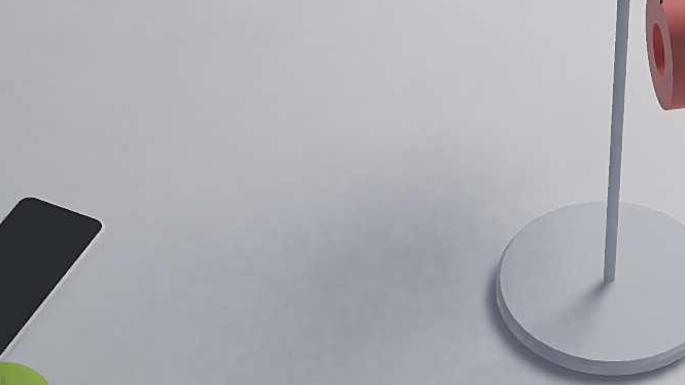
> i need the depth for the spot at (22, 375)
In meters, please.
1.57 m.
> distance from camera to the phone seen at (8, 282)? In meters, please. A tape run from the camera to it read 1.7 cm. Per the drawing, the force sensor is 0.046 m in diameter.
That 1.7 cm doesn't fit this picture. I'd estimate 1.7 m.
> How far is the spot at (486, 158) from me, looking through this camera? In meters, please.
1.78 m.
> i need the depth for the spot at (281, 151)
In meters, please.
1.79 m.
